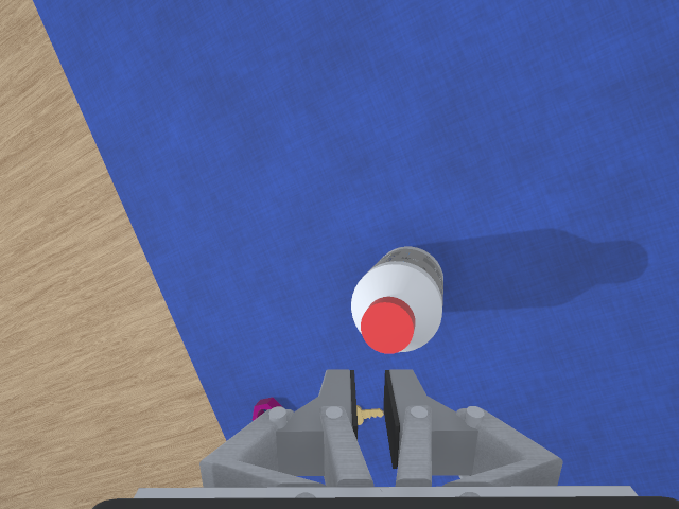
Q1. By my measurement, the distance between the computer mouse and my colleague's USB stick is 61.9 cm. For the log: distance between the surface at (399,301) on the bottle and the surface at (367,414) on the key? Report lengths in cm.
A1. About 18.9 cm

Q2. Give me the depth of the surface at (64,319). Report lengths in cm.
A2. About 171.1 cm

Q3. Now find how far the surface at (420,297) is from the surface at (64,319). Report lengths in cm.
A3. About 194.4 cm

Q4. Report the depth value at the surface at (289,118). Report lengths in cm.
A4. About 34.8 cm

